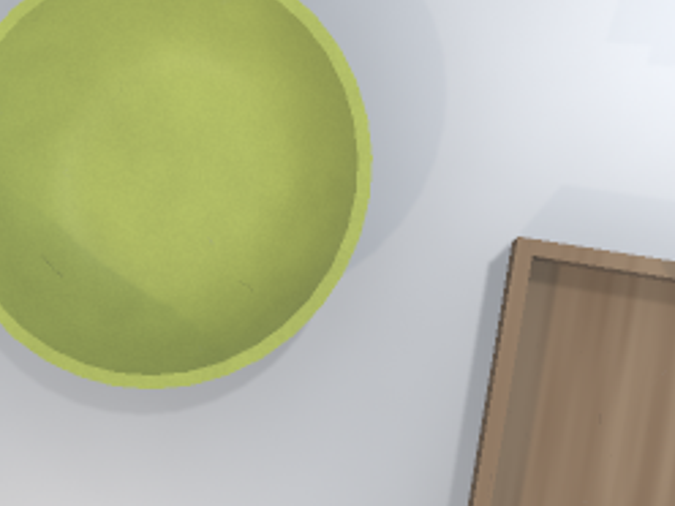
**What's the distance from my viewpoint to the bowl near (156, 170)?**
26.5 centimetres

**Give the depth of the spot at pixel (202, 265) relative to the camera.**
26.3 centimetres

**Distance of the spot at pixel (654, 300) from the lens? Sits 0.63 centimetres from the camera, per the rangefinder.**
Roughly 25.6 centimetres. The 0.63 centimetres figure must have the wrong number or unit.

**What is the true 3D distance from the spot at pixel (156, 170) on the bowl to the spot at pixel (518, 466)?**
10.7 centimetres

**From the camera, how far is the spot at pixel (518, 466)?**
25.6 centimetres

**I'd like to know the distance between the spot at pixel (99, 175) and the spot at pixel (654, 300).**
13 centimetres

